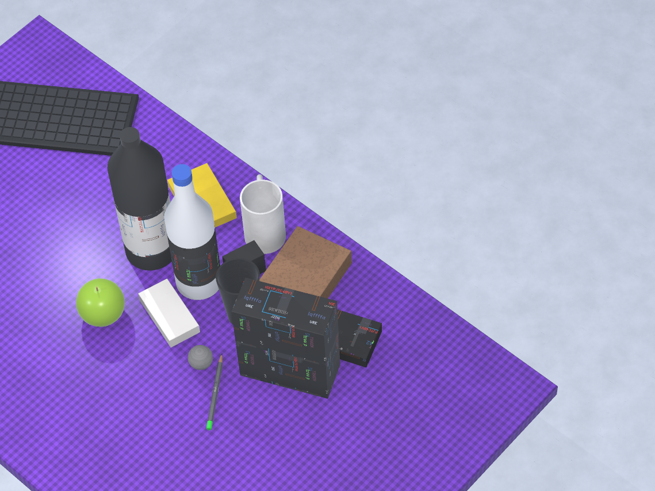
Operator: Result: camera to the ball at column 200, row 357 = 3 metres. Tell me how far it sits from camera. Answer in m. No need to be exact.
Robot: 3 metres.
